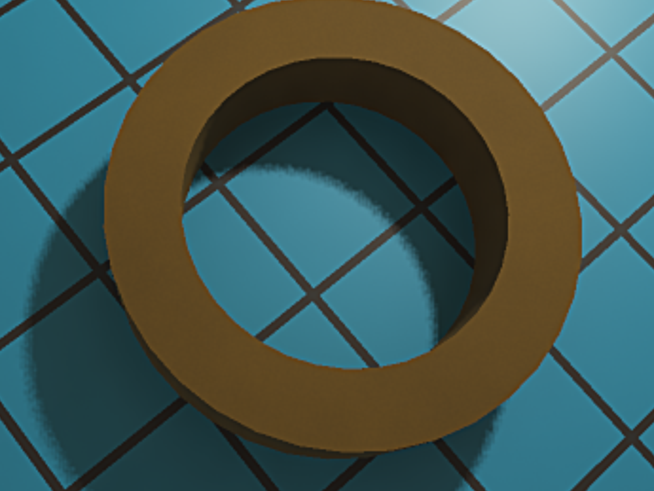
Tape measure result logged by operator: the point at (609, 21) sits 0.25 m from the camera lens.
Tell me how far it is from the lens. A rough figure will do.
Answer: 0.25 m.
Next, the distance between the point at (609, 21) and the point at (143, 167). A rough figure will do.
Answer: 0.14 m.
